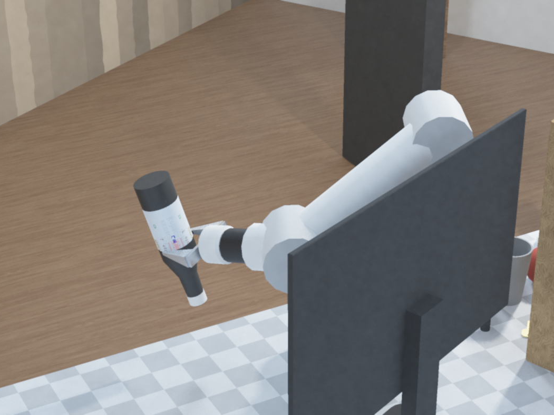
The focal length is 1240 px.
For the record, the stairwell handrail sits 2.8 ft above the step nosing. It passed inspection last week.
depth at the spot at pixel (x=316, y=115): 15.8 ft
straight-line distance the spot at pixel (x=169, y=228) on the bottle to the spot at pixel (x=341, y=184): 1 ft
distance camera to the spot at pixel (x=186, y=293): 6.7 ft
